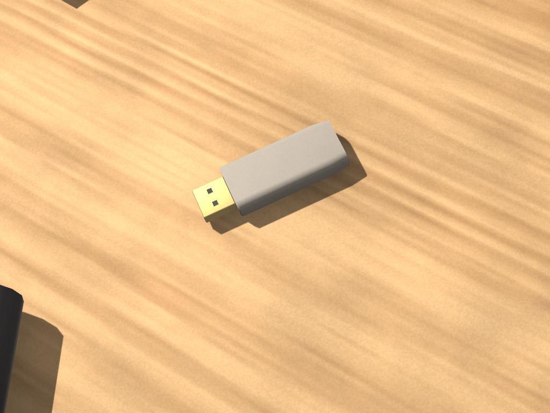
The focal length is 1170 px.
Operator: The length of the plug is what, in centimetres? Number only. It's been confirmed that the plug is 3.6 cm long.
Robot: 3.6
